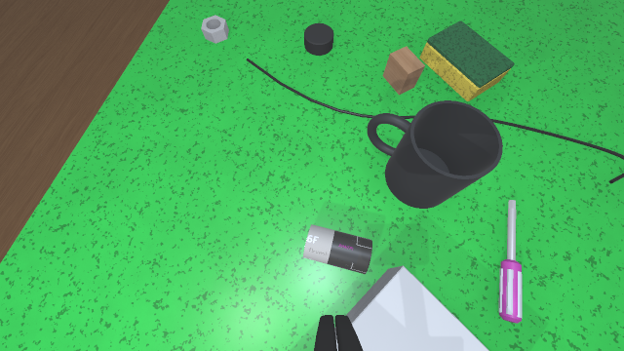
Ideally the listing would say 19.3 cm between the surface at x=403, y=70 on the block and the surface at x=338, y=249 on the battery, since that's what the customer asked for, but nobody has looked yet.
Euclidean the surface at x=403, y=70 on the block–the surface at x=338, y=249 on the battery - 22.4 cm
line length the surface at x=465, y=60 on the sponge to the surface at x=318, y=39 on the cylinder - 18.8 cm
